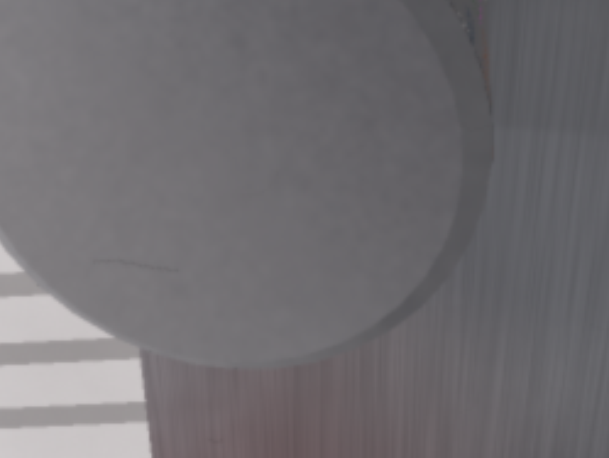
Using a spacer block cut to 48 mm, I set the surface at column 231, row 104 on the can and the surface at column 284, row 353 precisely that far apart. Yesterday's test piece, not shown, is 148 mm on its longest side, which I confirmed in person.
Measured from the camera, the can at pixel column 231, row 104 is 180 mm away.
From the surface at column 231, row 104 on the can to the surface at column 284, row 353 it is 48 mm.
